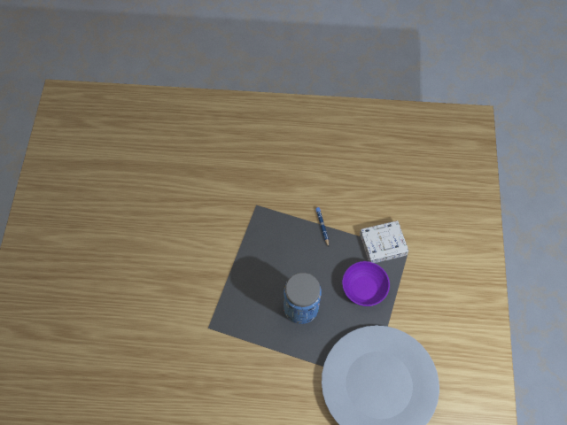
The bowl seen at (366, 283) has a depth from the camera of 5.1 ft.
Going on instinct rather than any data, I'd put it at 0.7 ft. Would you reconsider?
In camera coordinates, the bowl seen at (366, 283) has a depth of 5.1 ft.
